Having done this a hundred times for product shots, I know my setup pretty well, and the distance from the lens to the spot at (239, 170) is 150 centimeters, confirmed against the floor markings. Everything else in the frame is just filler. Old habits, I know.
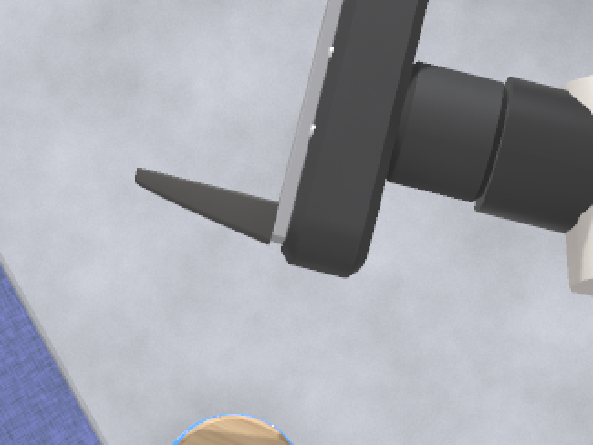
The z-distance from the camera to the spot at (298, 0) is 152 centimeters.
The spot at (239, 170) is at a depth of 150 centimeters.
